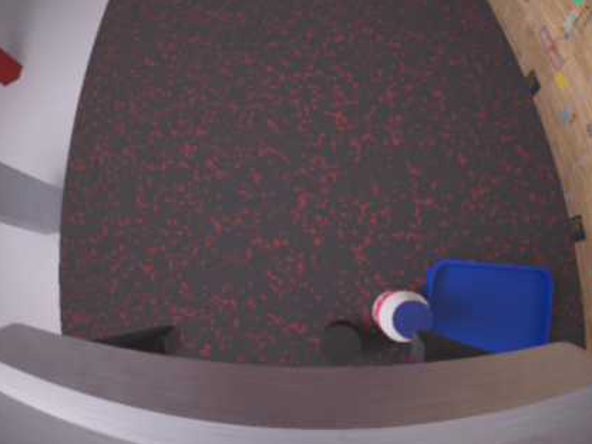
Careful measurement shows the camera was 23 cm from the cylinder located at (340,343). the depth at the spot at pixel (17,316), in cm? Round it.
Depth: 117 cm.
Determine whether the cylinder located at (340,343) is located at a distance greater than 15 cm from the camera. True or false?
True.
